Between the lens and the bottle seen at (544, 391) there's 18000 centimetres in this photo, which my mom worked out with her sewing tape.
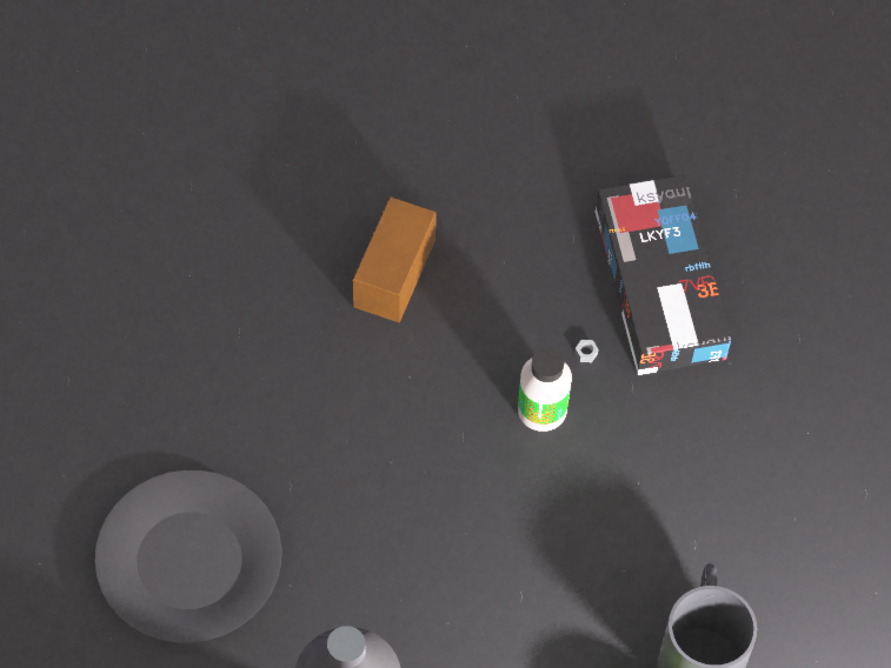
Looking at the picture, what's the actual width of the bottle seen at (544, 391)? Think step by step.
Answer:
18000 centimetres can't be right, so I'll go by the picture.
Distance ~ 235.7 cm
Edges: (520, 386), (568, 392)
Apparent size = sqrt((568 - 520)**2 + (392 - 386)**2) = 48 px
Focal length ~ 2540 px
True size = distance * apparent size / focal length = 235.7 * 48 / 2540 = 4.5 cm
